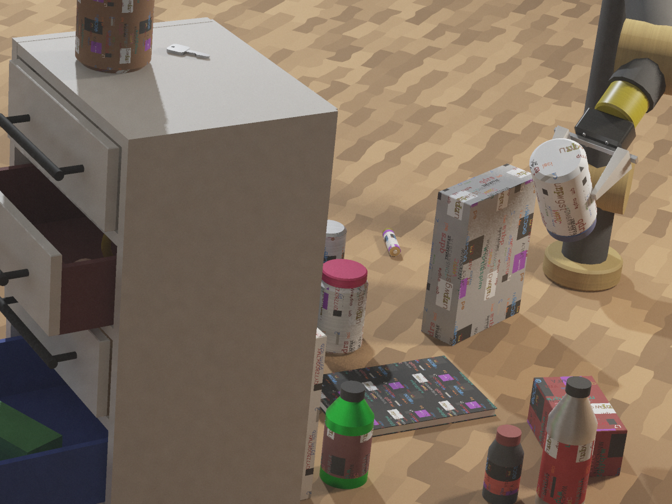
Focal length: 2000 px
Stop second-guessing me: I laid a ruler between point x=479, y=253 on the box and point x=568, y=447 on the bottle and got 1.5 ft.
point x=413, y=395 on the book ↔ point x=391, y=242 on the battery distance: 1.5 ft.
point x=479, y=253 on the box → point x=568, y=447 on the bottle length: 1.5 ft.
